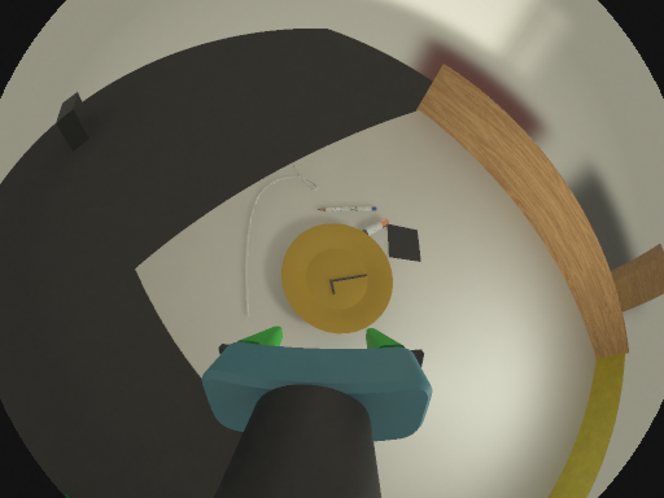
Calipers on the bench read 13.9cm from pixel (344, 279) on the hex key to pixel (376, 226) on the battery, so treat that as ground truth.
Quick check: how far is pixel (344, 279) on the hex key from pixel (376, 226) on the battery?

Straight line: 13.9cm.

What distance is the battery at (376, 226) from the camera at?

It's 47.7cm away.

